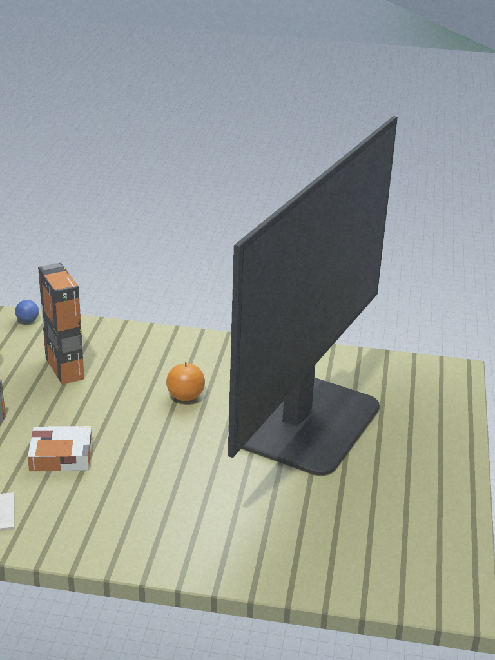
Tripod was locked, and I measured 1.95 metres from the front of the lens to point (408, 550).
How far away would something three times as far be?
5.85 metres
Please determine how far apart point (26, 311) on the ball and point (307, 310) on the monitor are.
approx. 0.82 metres
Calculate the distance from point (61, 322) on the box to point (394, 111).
approx. 4.98 metres
